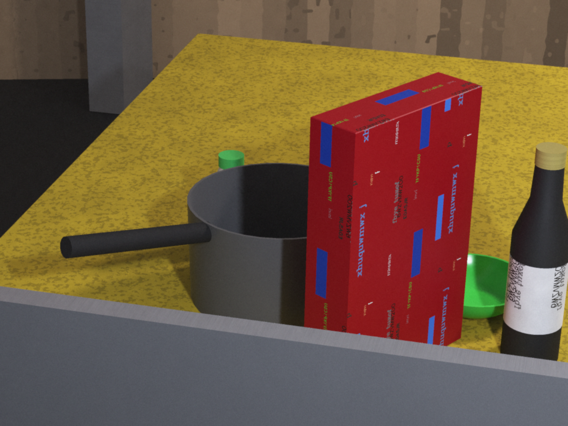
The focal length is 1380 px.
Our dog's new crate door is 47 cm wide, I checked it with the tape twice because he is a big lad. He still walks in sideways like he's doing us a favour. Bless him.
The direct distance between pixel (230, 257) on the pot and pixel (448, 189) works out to 24 cm.
